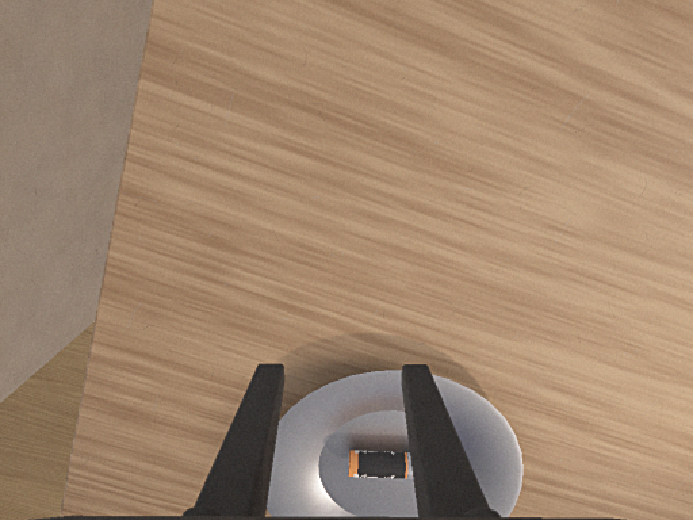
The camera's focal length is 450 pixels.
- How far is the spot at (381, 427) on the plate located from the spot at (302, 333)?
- 7.4 cm
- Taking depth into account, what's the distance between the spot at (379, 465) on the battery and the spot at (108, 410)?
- 16.2 cm
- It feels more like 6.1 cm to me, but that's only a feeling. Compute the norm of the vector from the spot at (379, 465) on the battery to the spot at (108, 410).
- 16.2 cm
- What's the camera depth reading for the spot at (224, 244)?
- 22.8 cm
